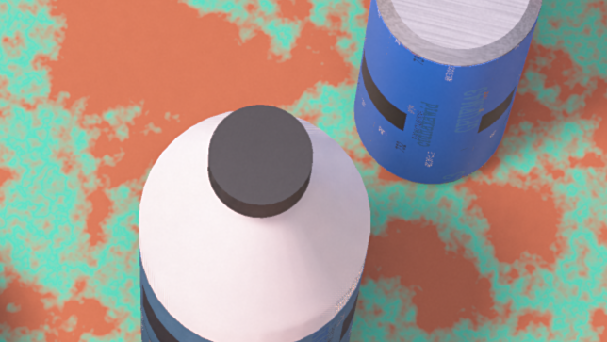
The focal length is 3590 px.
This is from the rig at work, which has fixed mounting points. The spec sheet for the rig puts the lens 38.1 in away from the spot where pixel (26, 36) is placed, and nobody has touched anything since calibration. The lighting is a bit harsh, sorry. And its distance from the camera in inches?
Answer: 38.1 in
